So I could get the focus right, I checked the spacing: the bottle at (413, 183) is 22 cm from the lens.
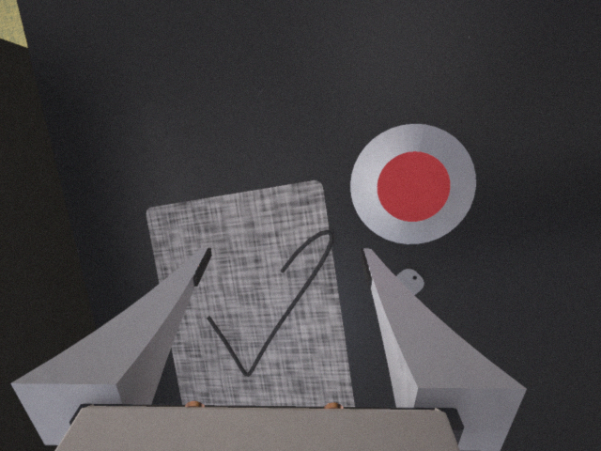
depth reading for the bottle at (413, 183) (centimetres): 22
